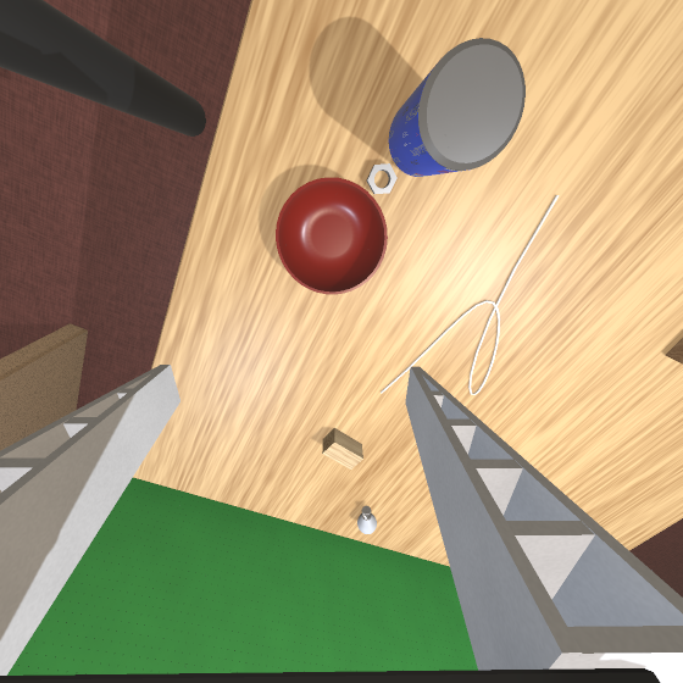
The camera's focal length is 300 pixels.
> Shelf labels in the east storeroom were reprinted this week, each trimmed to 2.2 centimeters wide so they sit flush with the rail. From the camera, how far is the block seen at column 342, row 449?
43.8 centimeters
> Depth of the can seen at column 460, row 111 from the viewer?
18.2 centimeters
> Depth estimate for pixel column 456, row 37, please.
25.7 centimeters
